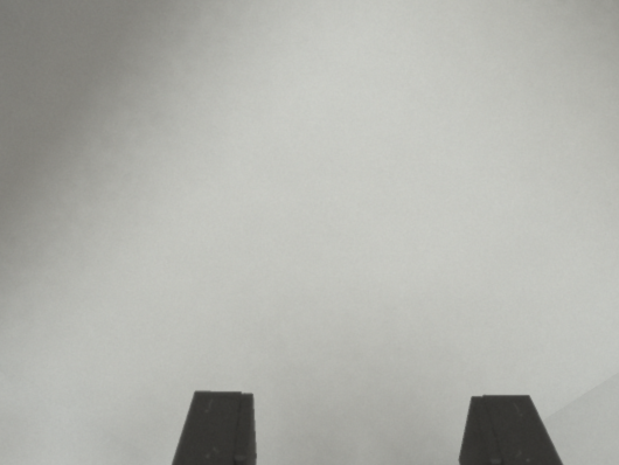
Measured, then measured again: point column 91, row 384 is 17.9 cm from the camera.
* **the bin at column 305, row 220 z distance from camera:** 14.9 cm.
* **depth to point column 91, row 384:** 17.9 cm.
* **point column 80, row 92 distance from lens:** 13.4 cm.
